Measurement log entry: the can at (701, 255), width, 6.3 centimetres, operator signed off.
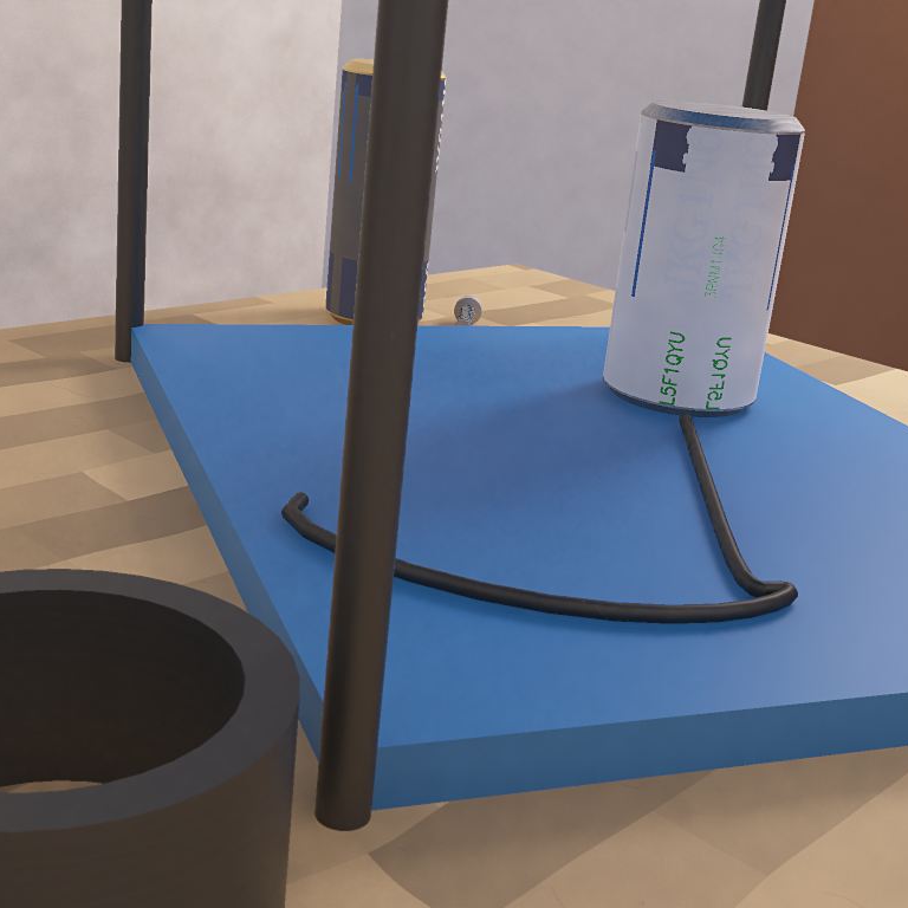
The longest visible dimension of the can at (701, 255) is 12.4 centimetres.
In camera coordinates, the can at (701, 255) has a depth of 53.6 centimetres.
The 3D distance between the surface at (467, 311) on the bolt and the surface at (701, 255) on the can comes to 20.5 centimetres.
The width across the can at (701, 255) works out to 6.3 centimetres.
